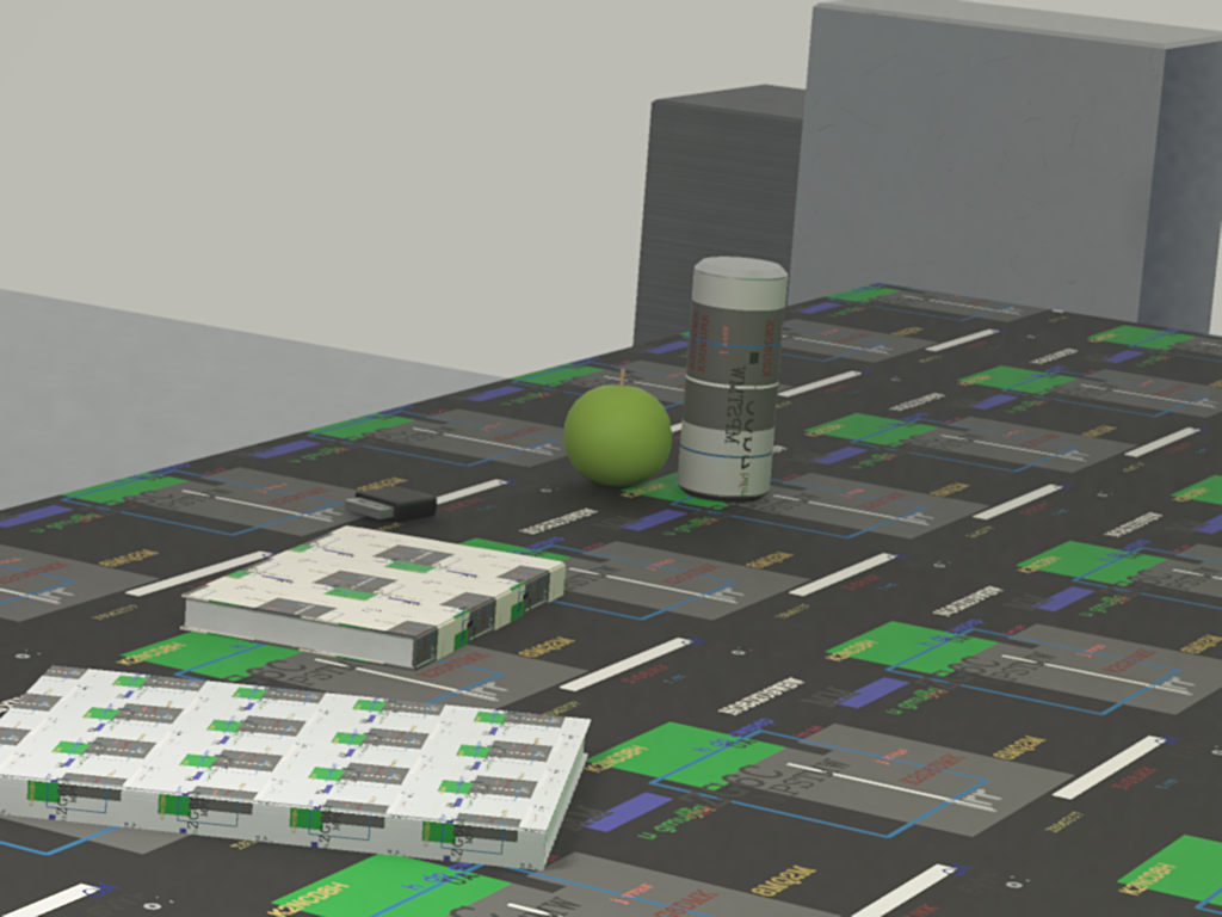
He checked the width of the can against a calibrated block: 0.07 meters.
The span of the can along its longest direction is 0.19 meters.
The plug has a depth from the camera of 2.76 meters.
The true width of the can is 0.07 meters.
